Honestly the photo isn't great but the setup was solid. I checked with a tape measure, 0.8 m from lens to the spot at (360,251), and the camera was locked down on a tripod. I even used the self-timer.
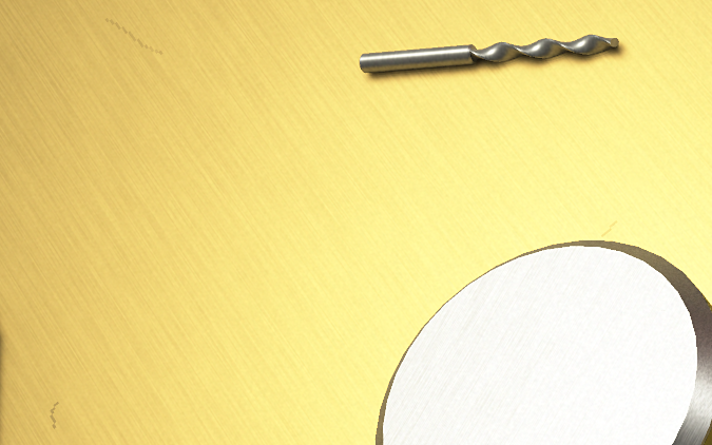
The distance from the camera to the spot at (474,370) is 0.73 m.
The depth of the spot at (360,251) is 0.8 m.
